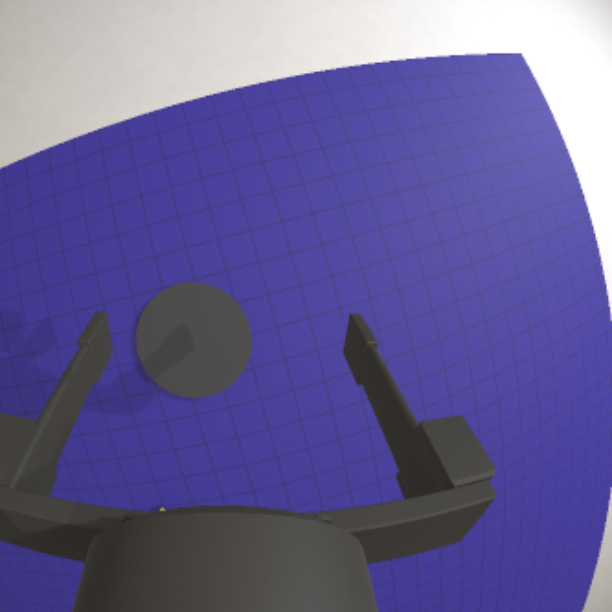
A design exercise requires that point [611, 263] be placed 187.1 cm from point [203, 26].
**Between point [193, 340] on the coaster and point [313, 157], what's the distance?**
17 cm.

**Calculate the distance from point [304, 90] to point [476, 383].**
28.9 cm.

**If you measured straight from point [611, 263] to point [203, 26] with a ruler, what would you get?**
169.5 cm.

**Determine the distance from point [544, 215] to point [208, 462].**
37.6 cm.

